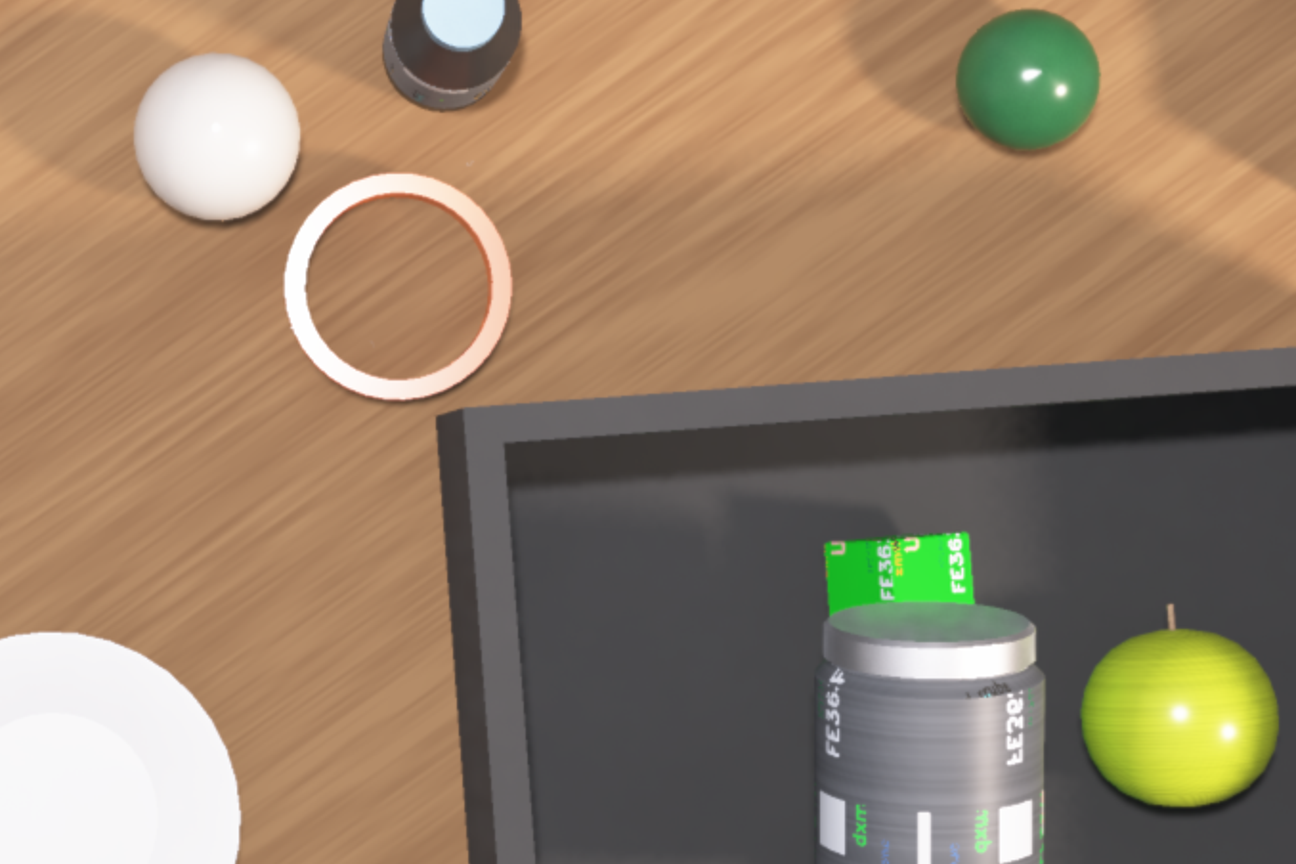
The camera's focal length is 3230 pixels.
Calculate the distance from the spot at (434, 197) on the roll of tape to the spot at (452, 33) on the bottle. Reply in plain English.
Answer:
About 116 mm, straight-line.
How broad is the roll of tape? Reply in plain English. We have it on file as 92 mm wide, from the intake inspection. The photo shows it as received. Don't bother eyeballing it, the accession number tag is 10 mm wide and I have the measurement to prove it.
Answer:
I'll go with the given 92 mm.
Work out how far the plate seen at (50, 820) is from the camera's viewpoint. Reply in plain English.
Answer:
The camera is 1341 mm from the plate seen at (50, 820).
